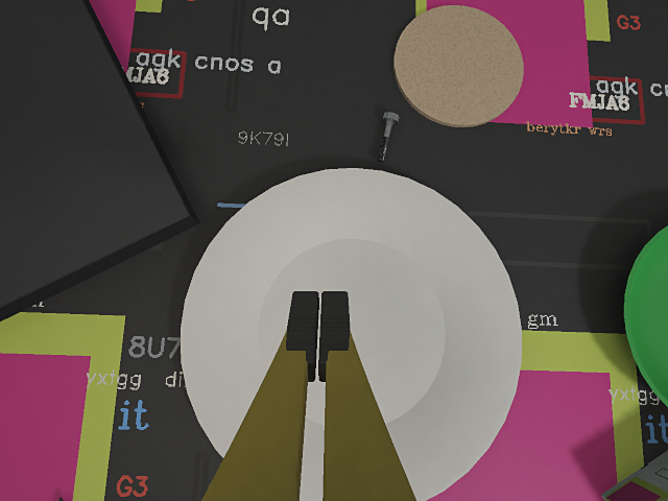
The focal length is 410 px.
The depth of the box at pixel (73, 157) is 259 millimetres.
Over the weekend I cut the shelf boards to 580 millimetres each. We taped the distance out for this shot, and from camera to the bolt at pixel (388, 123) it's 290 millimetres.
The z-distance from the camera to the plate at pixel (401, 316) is 273 millimetres.
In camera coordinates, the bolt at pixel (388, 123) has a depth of 290 millimetres.
